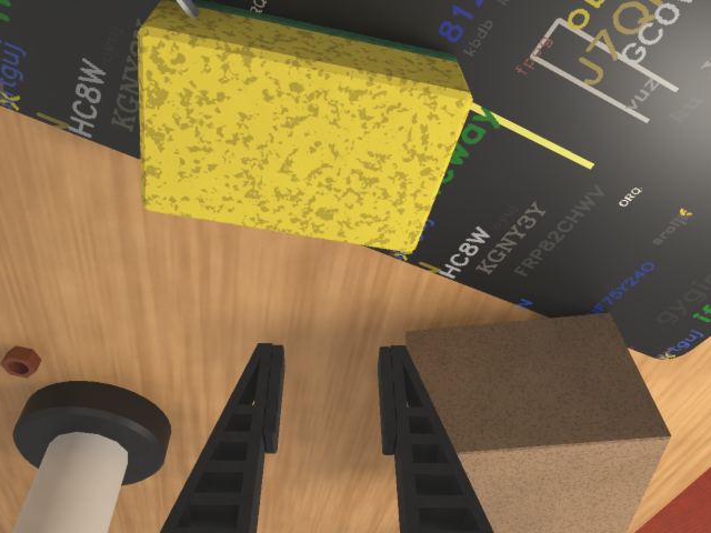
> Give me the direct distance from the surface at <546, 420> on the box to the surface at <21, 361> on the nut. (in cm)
27.1 centimeters
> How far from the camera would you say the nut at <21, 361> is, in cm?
30.3 centimeters
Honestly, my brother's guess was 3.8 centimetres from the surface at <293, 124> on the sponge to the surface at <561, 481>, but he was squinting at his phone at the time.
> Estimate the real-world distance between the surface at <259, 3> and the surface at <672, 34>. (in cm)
14.6 centimeters
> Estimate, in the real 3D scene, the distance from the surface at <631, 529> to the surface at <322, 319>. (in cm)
36.1 centimeters
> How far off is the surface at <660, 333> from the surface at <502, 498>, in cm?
12.6 centimeters
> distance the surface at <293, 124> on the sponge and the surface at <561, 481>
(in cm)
20.5 centimeters
